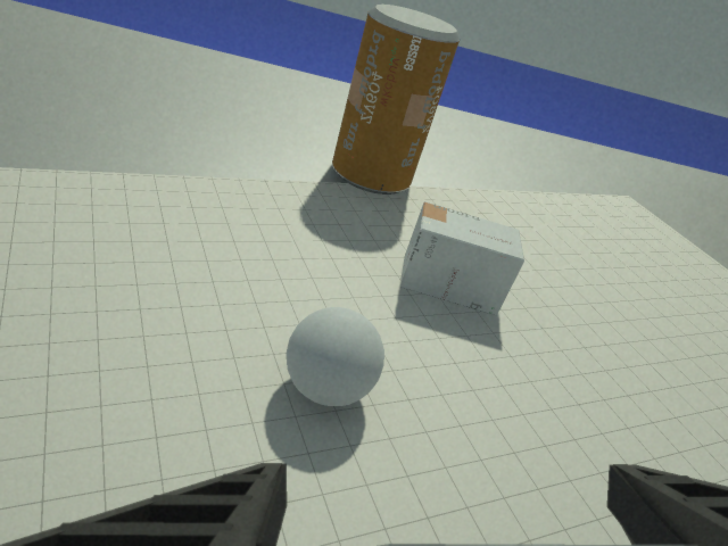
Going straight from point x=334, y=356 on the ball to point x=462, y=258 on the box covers 125 mm.
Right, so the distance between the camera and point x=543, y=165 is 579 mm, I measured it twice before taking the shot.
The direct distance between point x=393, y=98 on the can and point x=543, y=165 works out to 256 mm.
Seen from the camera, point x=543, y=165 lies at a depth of 579 mm.
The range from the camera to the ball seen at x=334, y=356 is 224 mm.
